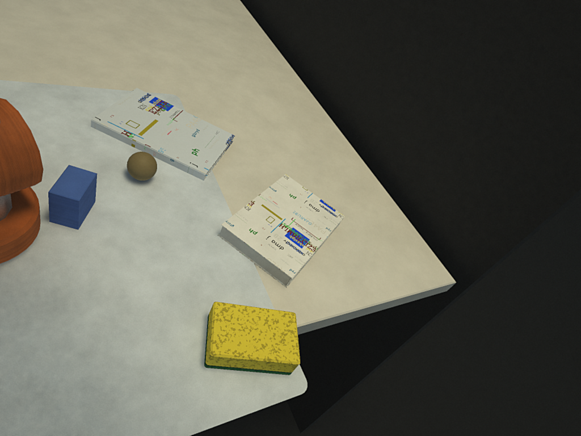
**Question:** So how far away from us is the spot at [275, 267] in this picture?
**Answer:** 53.8 centimetres

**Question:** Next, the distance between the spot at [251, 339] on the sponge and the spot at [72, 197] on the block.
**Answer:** 25.2 centimetres

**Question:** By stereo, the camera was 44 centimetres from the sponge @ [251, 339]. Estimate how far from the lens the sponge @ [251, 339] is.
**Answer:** 44 centimetres

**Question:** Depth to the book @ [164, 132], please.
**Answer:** 65.1 centimetres

